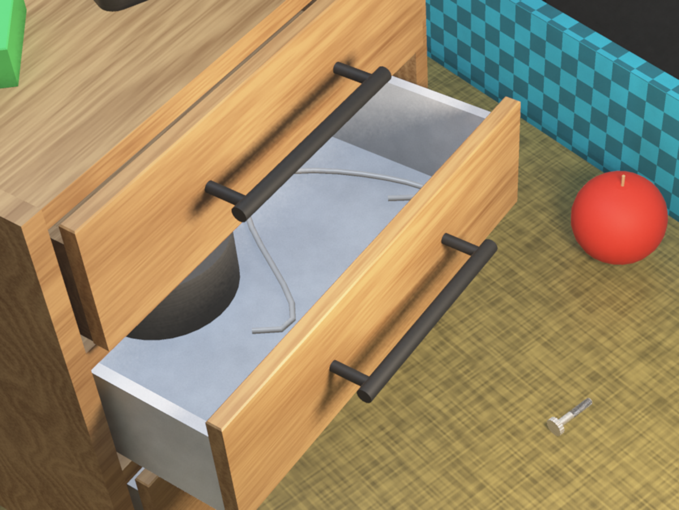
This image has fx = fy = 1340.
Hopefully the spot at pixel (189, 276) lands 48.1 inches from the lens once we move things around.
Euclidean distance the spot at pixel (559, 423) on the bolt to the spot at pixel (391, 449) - 4.9 inches
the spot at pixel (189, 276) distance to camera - 34.9 inches
